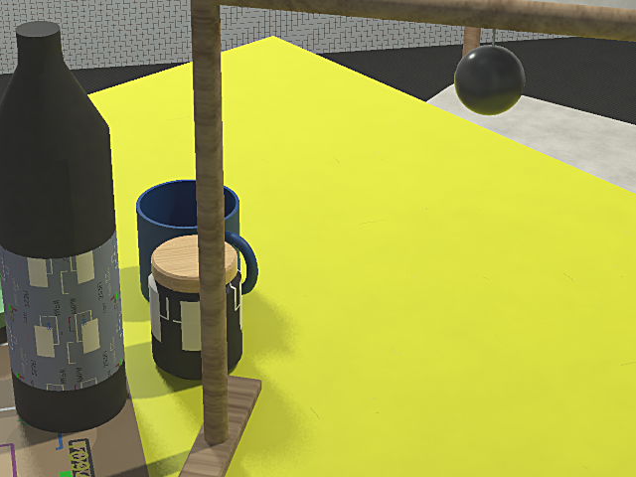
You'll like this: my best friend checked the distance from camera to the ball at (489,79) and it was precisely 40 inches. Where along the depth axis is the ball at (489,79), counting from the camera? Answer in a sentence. The depth of the ball at (489,79) is 40 inches.
